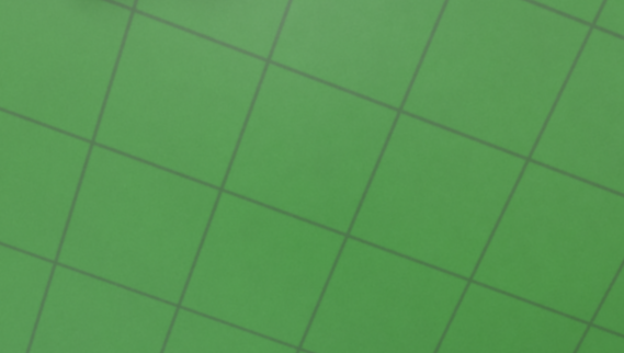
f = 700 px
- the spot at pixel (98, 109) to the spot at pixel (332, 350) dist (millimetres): 83
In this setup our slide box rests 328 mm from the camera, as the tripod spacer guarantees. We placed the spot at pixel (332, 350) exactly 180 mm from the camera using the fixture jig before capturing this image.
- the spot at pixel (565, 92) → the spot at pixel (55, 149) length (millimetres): 120
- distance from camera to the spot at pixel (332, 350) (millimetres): 180
